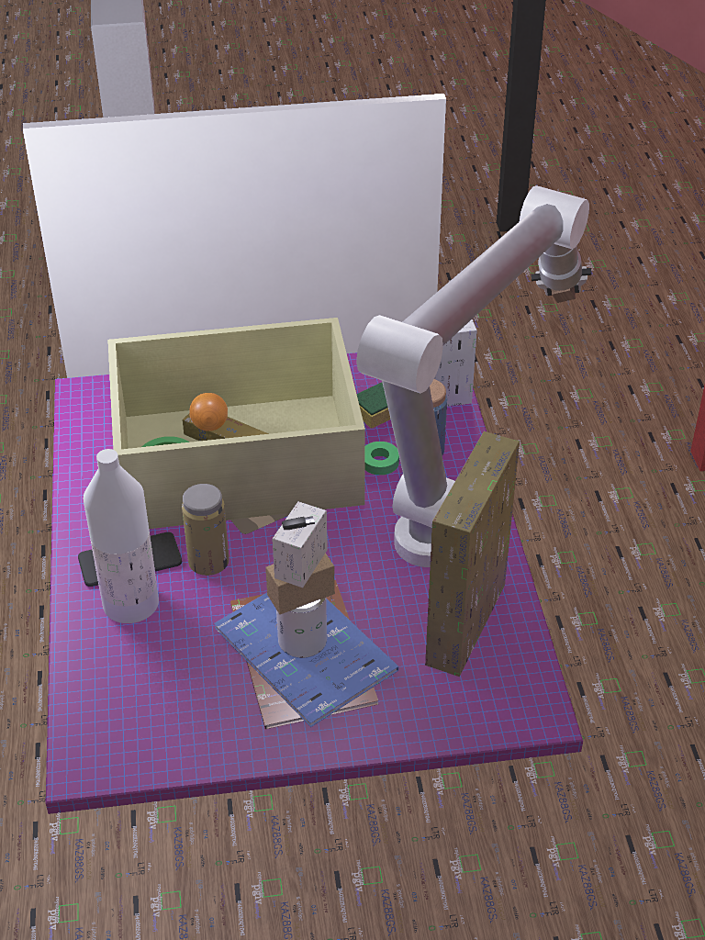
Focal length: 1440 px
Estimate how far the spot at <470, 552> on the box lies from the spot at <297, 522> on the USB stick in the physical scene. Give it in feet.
0.8 ft
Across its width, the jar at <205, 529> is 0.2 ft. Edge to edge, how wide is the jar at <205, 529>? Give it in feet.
0.2 ft
